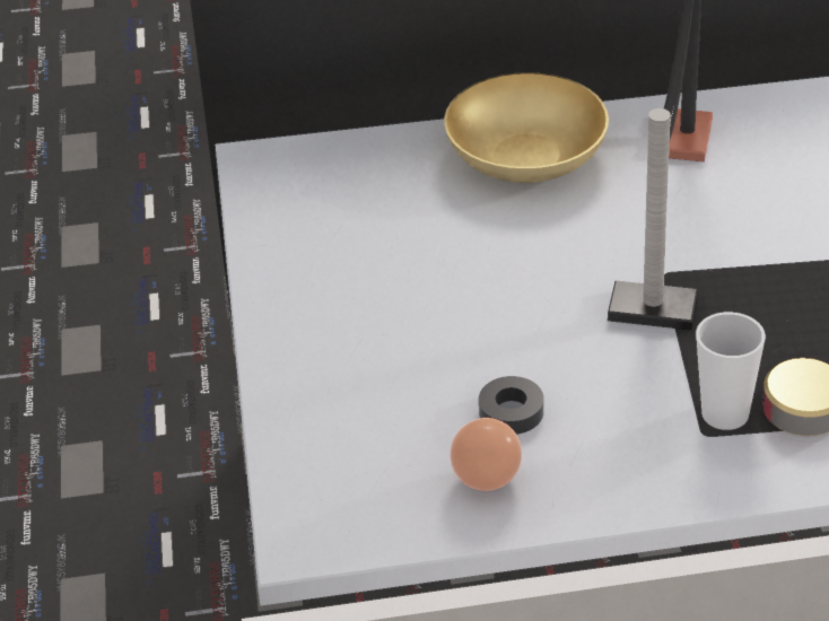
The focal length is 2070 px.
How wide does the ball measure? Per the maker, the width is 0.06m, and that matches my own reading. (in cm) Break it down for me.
Actual size = 6.0 cm (given)
No estimate is needed, so the answer is 6.0 cm.
